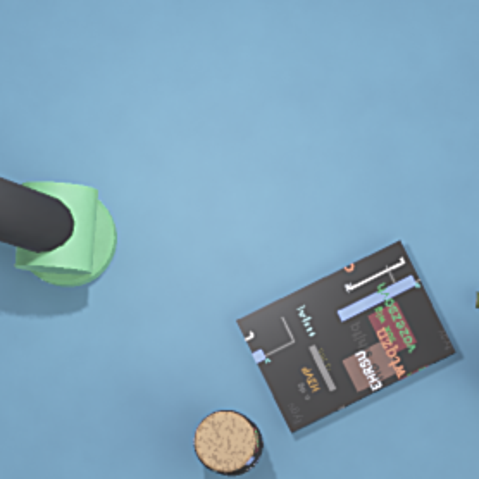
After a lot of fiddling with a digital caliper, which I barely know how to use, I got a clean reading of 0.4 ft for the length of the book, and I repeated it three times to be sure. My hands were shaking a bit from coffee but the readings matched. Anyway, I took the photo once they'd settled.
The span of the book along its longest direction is 0.4 ft.
